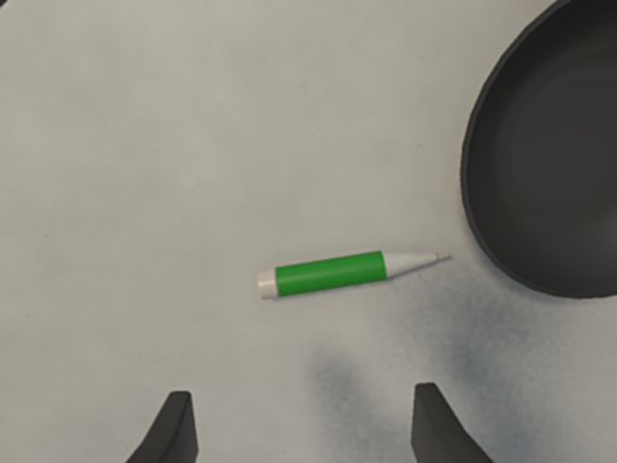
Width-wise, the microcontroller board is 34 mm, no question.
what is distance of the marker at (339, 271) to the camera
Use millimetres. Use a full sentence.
The z-distance from the camera to the marker at (339, 271) is 223 mm.

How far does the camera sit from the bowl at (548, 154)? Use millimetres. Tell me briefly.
The bowl at (548, 154) sits 218 mm from the camera.

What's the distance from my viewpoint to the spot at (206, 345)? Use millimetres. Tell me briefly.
The depth at the spot at (206, 345) is 254 mm.

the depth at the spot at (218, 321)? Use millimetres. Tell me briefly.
The depth at the spot at (218, 321) is 249 mm.

